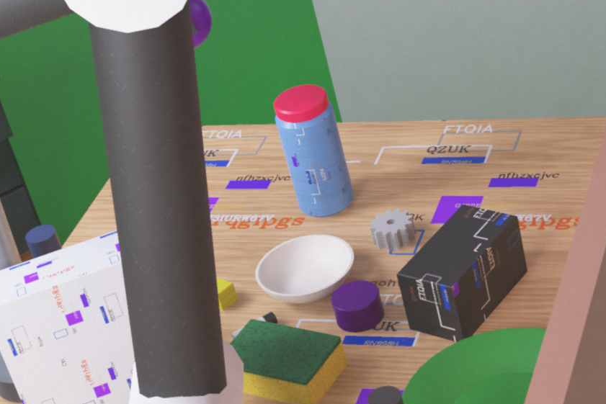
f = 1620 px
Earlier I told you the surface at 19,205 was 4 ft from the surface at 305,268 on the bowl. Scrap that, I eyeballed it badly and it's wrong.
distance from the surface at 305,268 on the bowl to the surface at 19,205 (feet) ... 5.2
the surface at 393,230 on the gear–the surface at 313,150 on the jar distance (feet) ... 0.4
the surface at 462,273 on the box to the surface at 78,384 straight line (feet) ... 1.3
